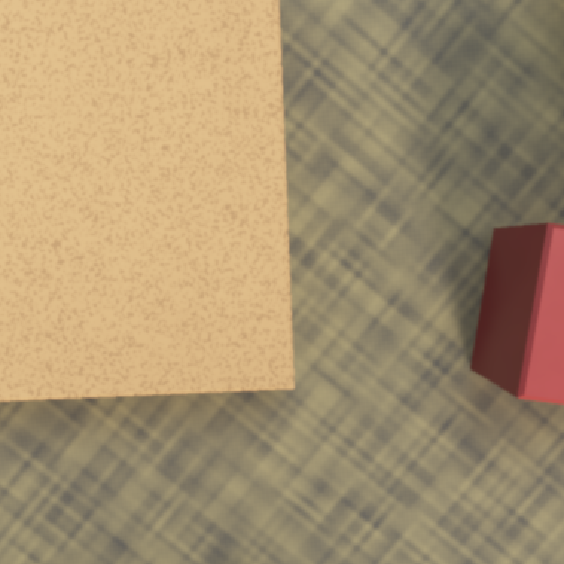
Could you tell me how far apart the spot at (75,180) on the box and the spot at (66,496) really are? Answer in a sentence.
A straight line from the spot at (75,180) on the box to the spot at (66,496) would be 3.8 in long.
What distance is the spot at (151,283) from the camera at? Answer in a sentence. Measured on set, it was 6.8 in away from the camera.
Seen from the camera, the spot at (151,283) lies at a depth of 6.8 in.
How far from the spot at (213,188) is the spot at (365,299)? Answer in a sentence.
Taking depth into account, the spot at (365,299) and the spot at (213,188) are 2.3 in apart.
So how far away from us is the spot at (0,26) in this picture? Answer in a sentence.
Along the camera's viewing axis, the spot at (0,26) is 6.7 in out.
